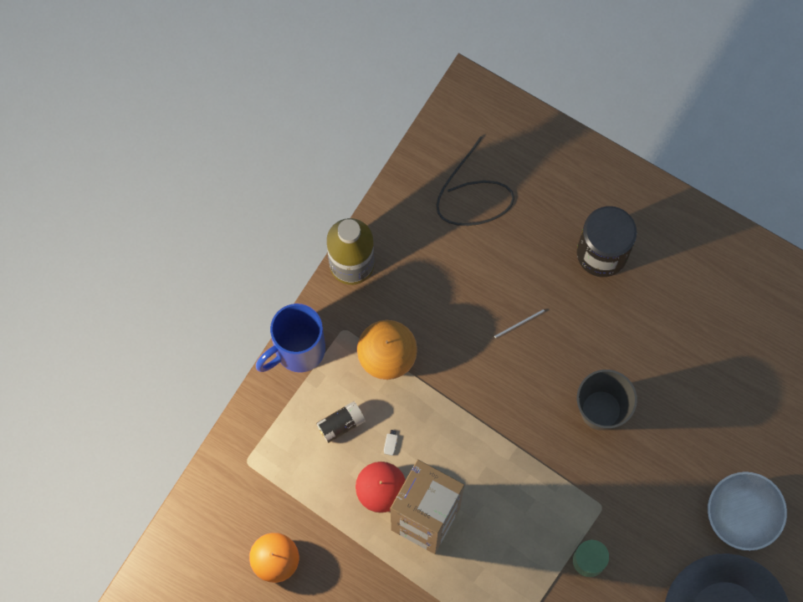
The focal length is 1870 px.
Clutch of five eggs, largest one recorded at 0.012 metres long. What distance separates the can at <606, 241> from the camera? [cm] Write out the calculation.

Physical size ≈ 7.1 cm
Endpoints: (582, 233), (631, 249)
Apparent size = √((631 − 582)² + (249 − 233)²) = 52 px
Distance = focal length × physical size / apparent size = 1870 × 7.1 / 52 = 255.3 cm
